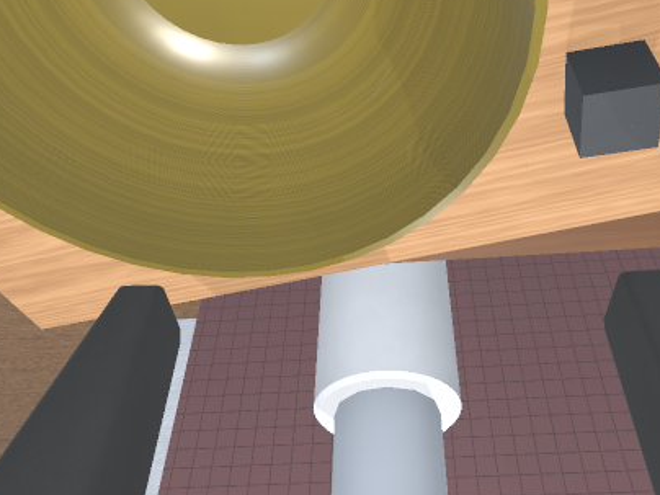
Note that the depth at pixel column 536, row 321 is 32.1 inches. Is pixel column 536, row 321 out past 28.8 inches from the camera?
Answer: Yes
